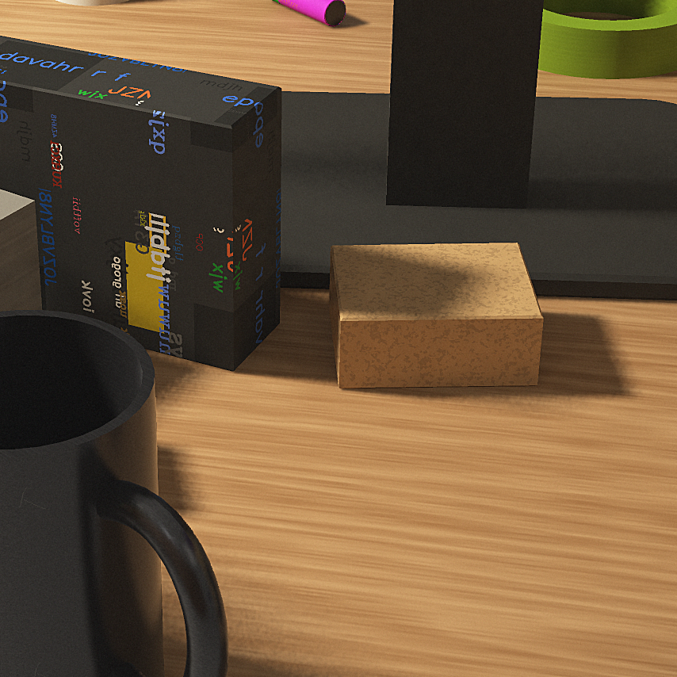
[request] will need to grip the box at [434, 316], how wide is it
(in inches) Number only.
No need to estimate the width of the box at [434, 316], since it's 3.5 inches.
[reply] 3.5
